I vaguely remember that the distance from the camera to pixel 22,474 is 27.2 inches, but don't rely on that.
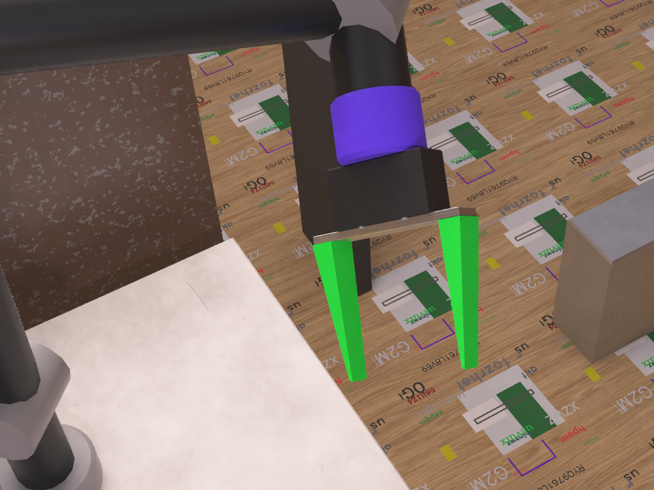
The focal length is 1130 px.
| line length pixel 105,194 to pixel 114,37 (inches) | 19.9 |
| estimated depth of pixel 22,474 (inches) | 37.5 |
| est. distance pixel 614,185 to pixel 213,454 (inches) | 63.5 |
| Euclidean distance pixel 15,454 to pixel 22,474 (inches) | 2.3 |
